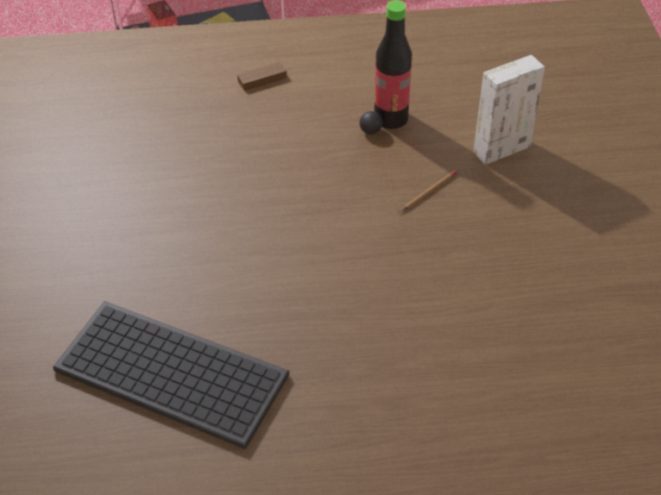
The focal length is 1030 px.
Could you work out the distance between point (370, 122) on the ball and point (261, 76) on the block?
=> Roughly 0.24 m.
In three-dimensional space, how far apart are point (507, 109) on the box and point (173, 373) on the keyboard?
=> approx 0.67 m
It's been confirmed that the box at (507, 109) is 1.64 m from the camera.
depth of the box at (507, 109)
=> 1.64 m.
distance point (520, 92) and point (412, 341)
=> Straight line: 0.45 m.
